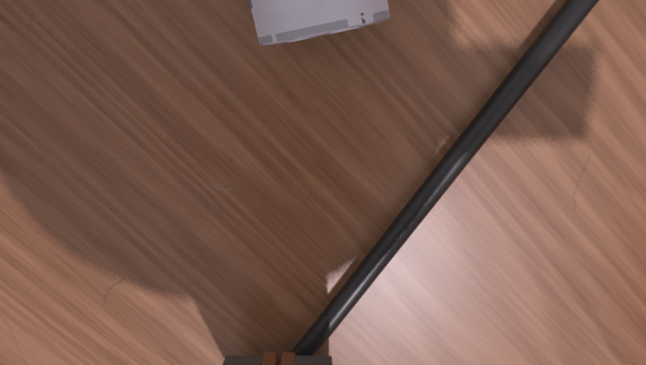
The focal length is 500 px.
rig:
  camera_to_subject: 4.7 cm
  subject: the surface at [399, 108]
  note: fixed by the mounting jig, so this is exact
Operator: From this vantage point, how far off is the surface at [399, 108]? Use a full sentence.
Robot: The scene depth at the surface at [399, 108] is 4.7 cm.
